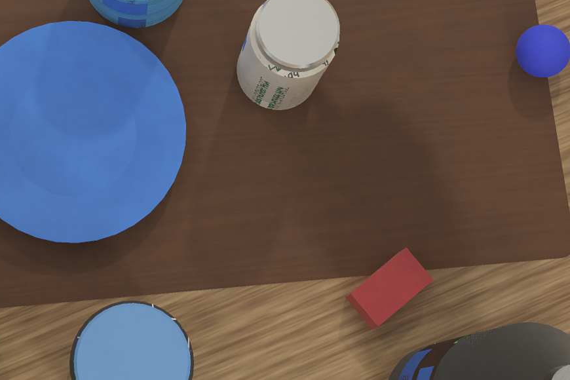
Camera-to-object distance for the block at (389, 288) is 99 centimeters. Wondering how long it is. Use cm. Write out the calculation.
Distance = 99.0 cm (as stated)
Opposite edges: (359, 313), (419, 263)
Size in the image = √((419 − 359)² + (313 − 263)²) = 78 px
Focal length ≈ 1360 px
Actual size = distance × size in the image / focal length = 99.0 × 78 / 1360 = 5.7 cm
